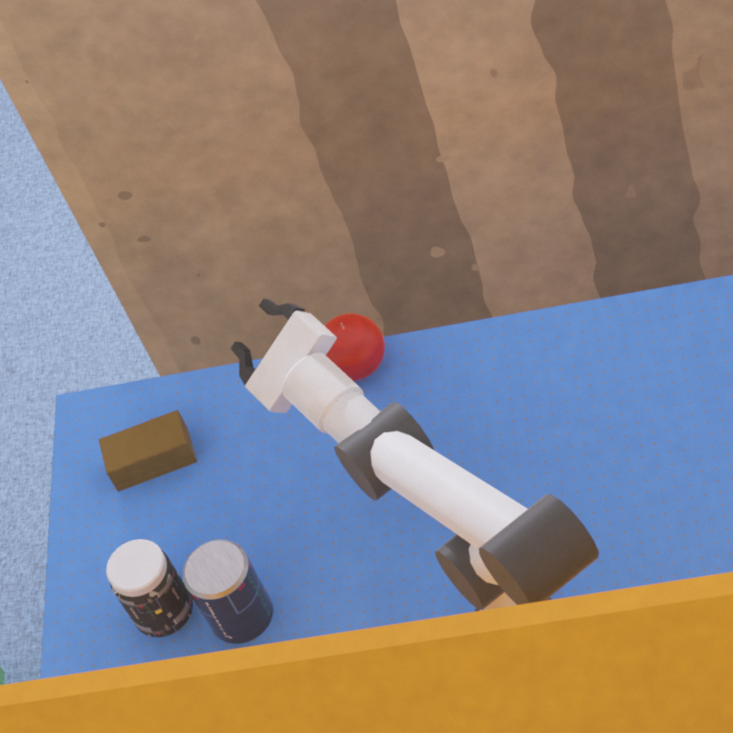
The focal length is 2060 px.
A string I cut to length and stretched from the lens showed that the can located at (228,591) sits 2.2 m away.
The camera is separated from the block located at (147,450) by 2.42 m.
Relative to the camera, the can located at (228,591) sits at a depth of 2.2 m.
